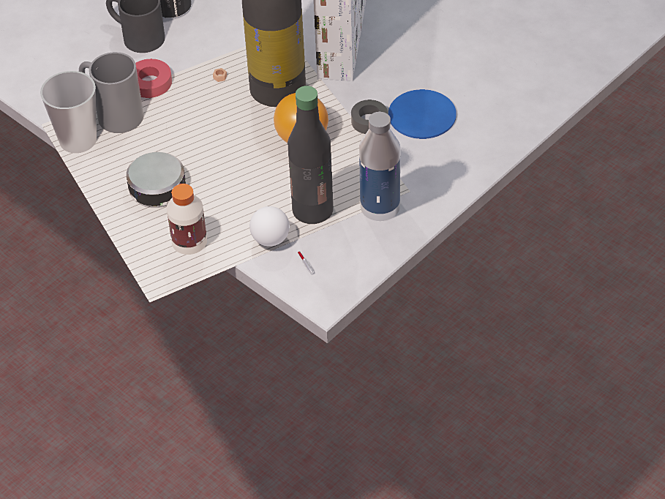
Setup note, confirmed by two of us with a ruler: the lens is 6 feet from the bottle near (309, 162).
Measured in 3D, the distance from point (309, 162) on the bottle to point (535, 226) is 3 feet.
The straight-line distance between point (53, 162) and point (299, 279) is 4 feet.
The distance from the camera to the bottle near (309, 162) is 6 feet.
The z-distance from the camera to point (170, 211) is 6 feet.
